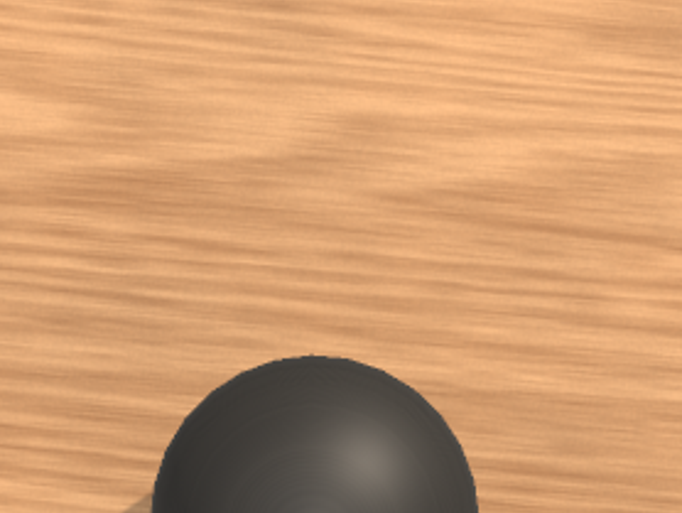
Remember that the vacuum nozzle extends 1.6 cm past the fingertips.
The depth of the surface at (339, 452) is 22.3 cm.
